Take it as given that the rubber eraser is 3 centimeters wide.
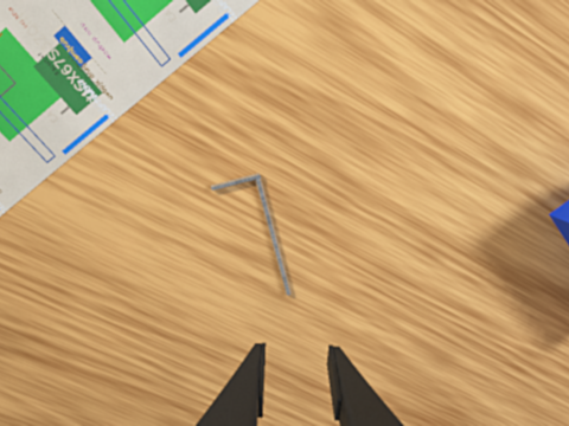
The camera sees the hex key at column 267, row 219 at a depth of 26 centimeters.
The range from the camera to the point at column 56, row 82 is 23 centimeters.
